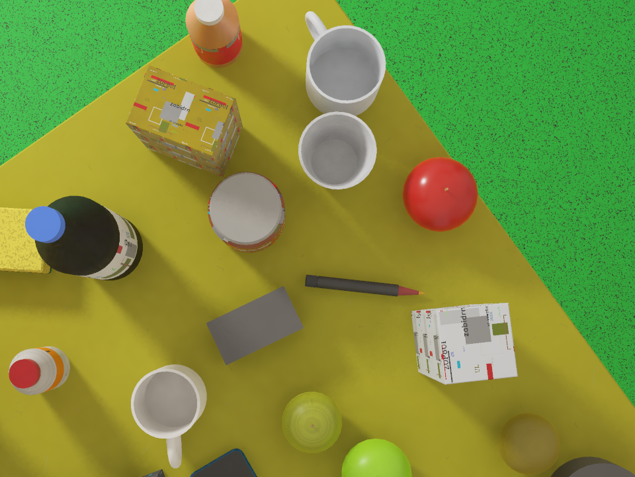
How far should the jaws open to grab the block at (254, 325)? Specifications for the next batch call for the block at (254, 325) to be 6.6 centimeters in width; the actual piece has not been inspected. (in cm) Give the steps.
Depth ≈ 105.3 cm
Opposite edges: (244, 304), (264, 346)
Apparent size = √((264 - 244)² + (346 - 304)²) = 47 px
Focal length ≈ 950 px
Real size = depth · apparent size / focal length = 105.3 · 47 / 950 = 5.2 cm
